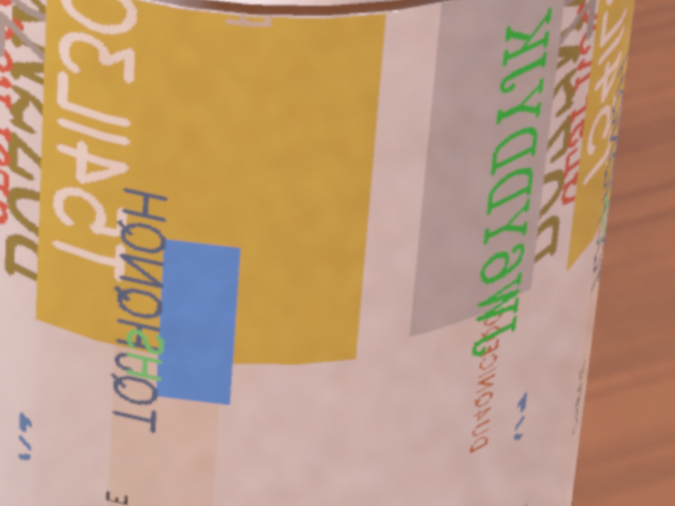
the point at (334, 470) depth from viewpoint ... 38.1 cm
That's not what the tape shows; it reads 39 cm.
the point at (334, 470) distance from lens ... 39 cm
